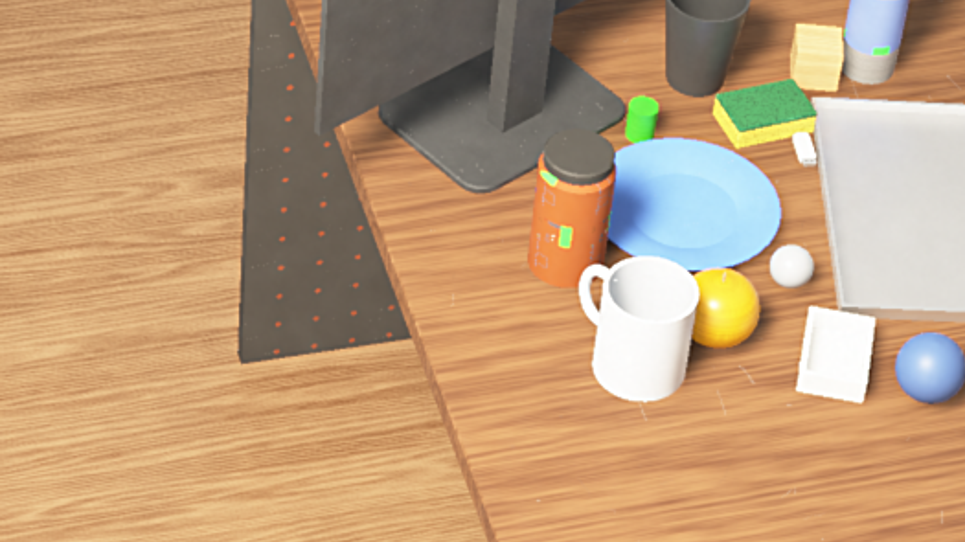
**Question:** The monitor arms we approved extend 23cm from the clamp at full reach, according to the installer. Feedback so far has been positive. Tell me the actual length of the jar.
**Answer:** 16cm

